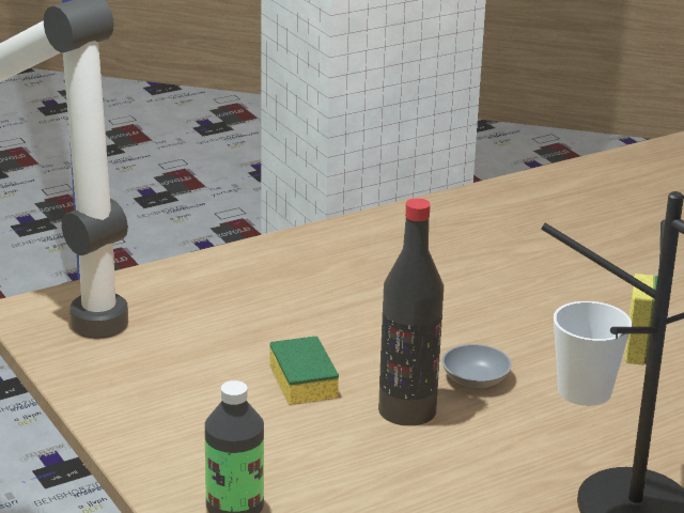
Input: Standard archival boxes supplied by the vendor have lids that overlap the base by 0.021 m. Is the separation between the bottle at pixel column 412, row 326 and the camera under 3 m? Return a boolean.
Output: true
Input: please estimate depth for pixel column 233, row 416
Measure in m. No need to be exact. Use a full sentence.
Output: In camera coordinates, pixel column 233, row 416 has a depth of 1.9 m.
